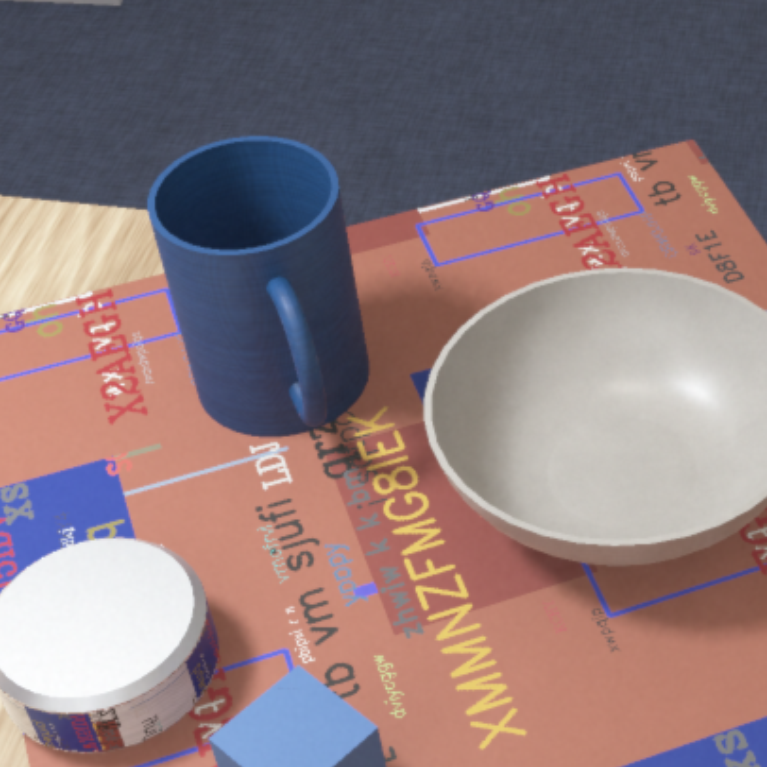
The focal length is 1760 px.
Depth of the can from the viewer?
~66.6 centimeters

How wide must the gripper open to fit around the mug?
~7.6 centimeters

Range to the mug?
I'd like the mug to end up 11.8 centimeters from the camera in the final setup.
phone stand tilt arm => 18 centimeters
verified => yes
~72.4 centimeters

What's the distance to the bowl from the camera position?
~79 centimeters

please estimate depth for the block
~61.9 centimeters

